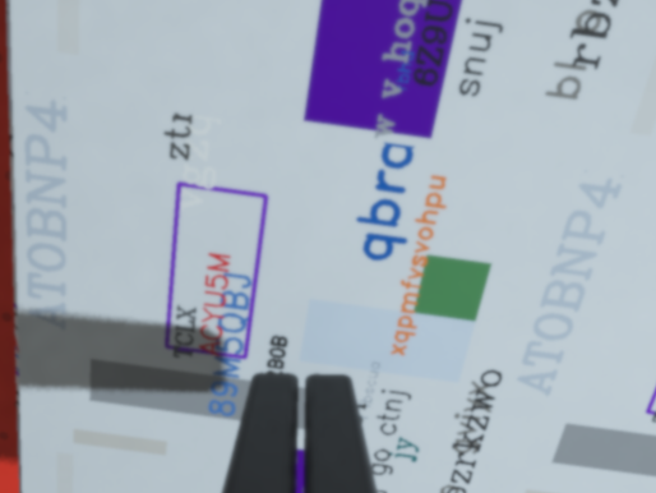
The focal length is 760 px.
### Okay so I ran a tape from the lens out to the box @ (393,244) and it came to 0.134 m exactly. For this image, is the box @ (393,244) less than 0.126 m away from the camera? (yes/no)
no

